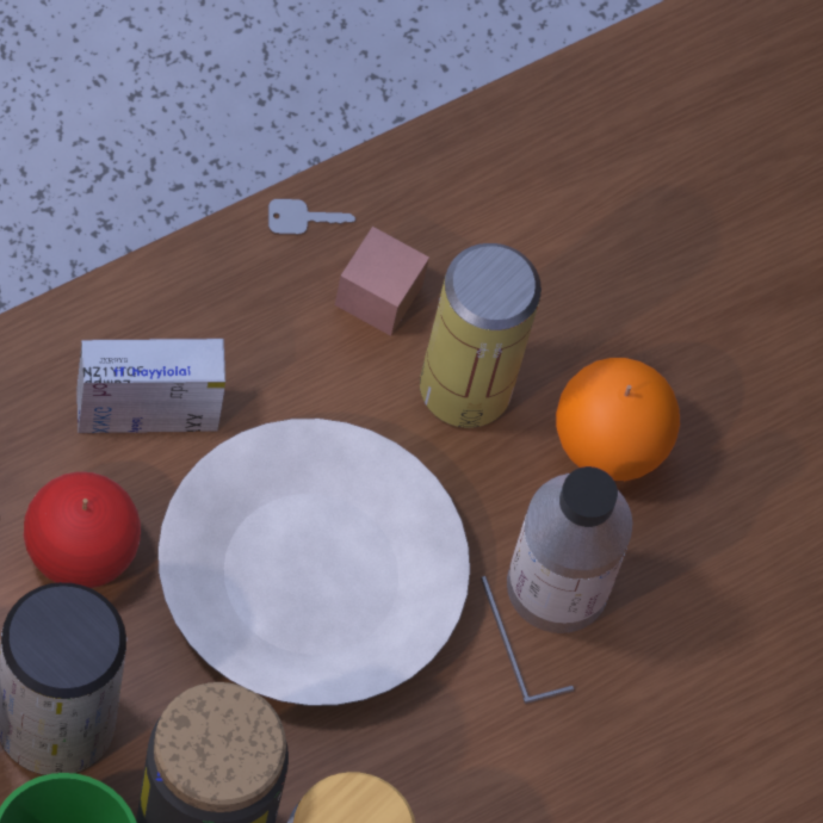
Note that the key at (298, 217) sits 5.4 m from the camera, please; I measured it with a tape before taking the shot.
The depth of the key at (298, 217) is 5.4 m.
